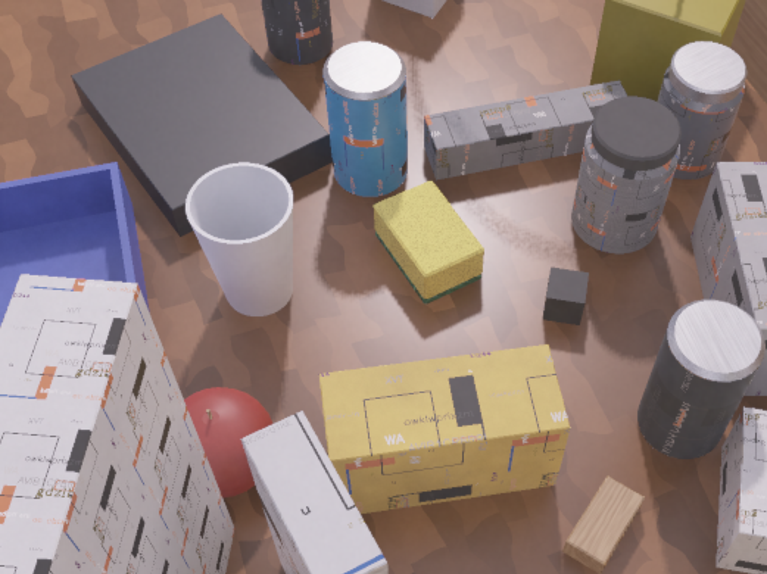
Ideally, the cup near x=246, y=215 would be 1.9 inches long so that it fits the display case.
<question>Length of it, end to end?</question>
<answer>4.6 inches</answer>
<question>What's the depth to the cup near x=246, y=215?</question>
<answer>31.5 inches</answer>
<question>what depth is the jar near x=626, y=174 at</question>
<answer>30.8 inches</answer>
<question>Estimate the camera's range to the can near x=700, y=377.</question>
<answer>26.2 inches</answer>
